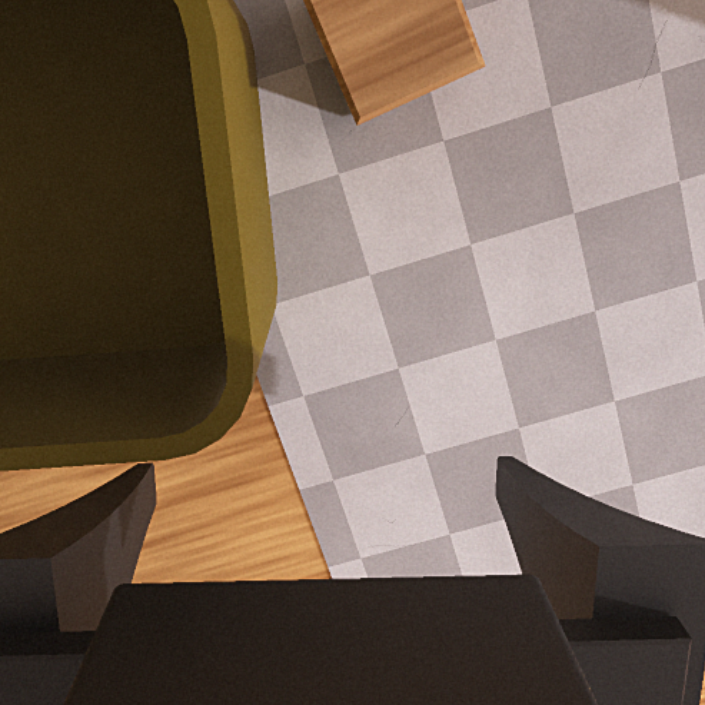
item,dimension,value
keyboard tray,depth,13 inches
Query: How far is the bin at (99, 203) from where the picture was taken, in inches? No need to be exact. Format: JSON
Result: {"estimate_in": 7}
